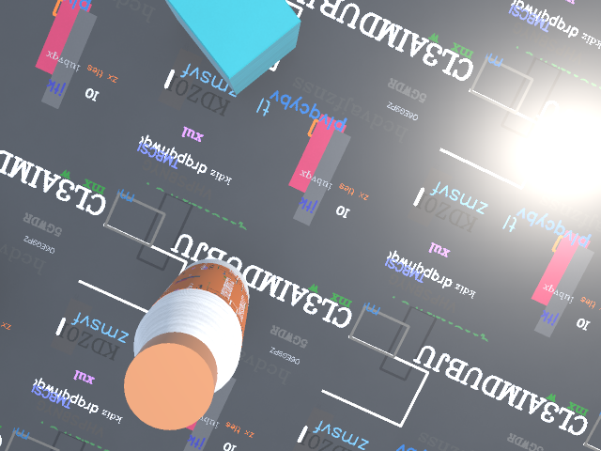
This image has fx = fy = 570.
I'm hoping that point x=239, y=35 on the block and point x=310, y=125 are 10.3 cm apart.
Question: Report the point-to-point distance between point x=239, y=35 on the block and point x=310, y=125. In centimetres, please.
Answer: around 7.6 cm

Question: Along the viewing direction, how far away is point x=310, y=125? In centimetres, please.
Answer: around 31.5 cm

